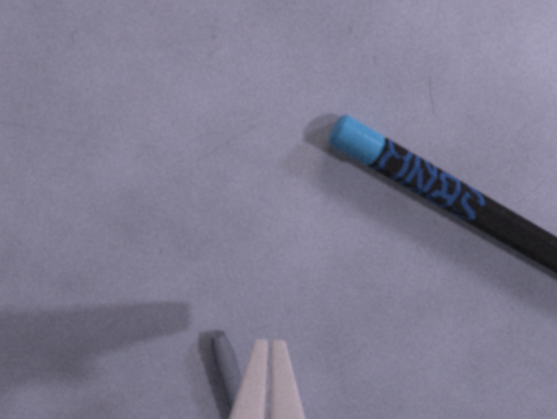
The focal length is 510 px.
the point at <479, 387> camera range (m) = 0.181
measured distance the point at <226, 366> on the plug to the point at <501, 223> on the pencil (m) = 0.098
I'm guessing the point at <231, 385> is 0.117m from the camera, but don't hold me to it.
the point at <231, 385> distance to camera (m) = 0.172
